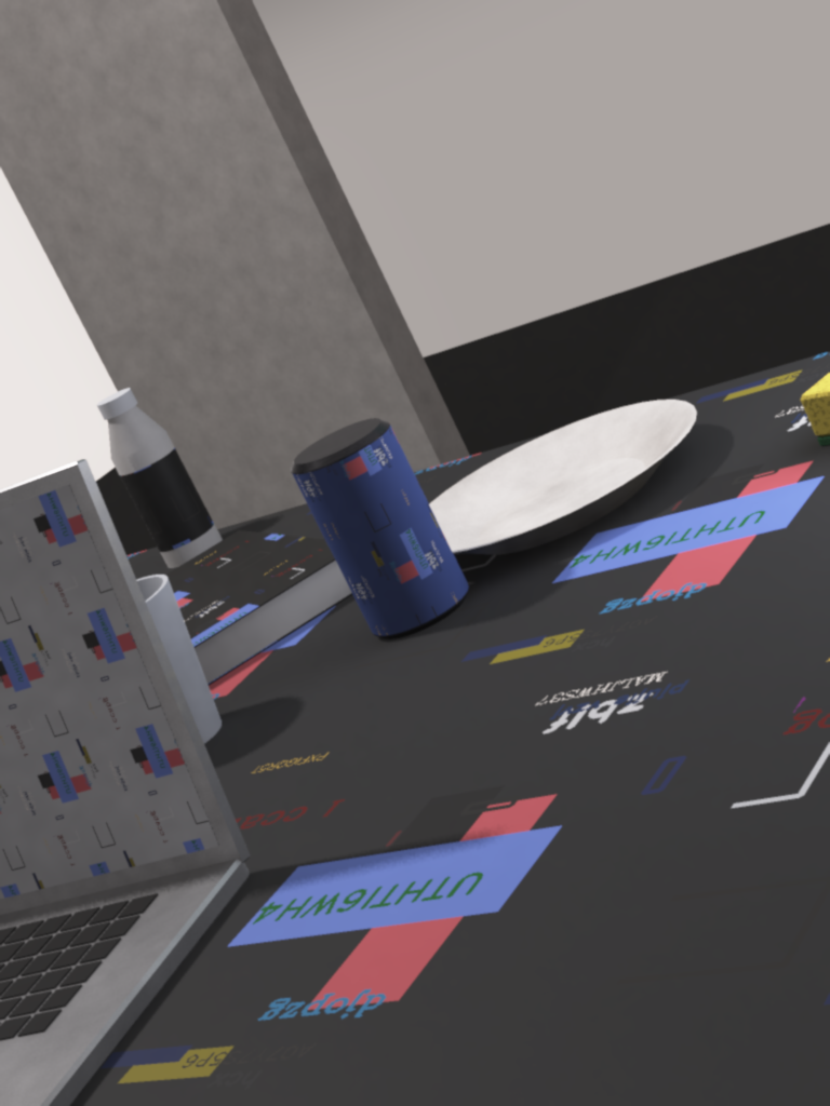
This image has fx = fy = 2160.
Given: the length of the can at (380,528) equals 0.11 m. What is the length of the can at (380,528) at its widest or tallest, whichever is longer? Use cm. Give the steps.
Actual size = 11.0 cm (given)
Answer: 11.0 cm
